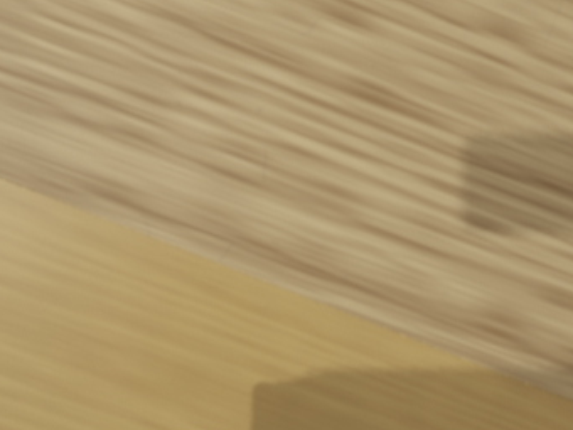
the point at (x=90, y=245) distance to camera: 19 cm
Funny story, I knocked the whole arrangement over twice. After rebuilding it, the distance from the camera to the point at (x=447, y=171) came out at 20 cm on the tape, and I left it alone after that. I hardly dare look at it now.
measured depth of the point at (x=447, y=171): 20 cm
